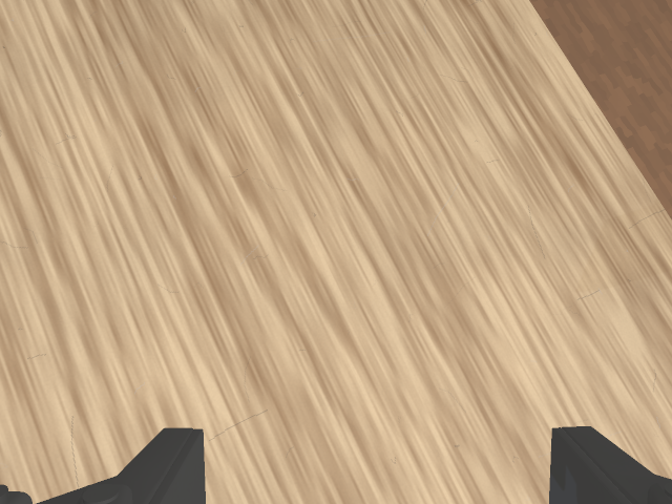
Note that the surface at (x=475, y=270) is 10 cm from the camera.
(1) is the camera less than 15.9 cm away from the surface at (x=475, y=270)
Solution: Yes.
